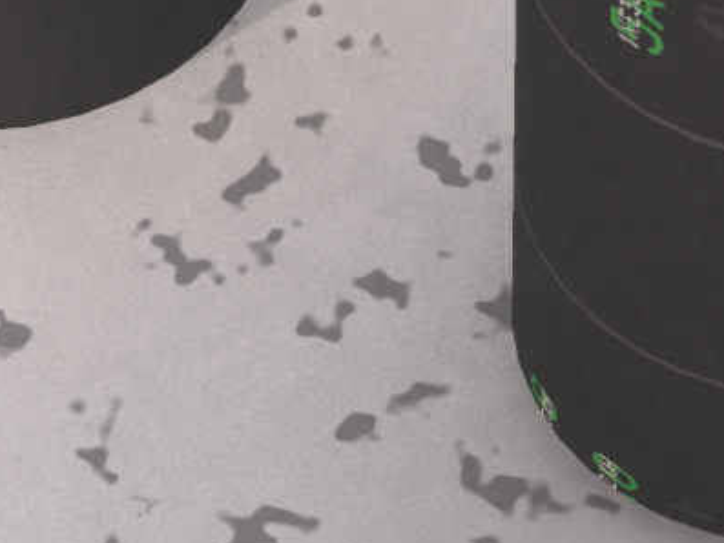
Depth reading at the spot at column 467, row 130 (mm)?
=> I'd estimate 549 mm.
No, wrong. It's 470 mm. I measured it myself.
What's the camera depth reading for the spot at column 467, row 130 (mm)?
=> It's 470 mm, as stated.
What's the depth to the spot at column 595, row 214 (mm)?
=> The camera is 404 mm from the spot at column 595, row 214.
